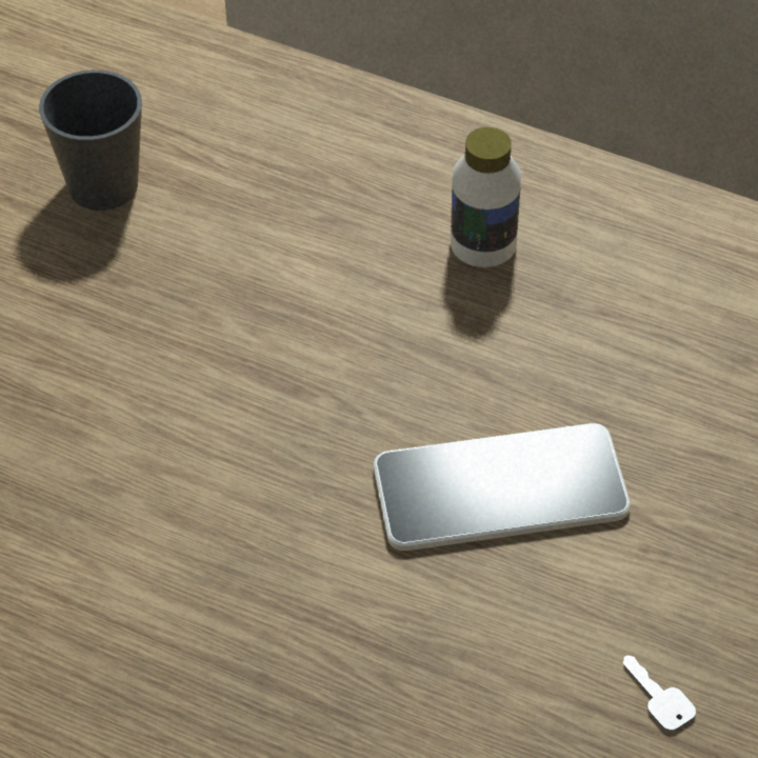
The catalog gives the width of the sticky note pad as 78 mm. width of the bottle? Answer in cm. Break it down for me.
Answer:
Distance from the camera ≈ 133.0 cm
Edges: (451, 196), (519, 198)
Span in the image = √((519 − 451)² + (198 − 196)²) = 68 px
Focal length ≈ 2020 px
Physical span = distance from the camera × span in the image ÷ focal length = 133.0 × 68 ÷ 2020 = 4.5 cm
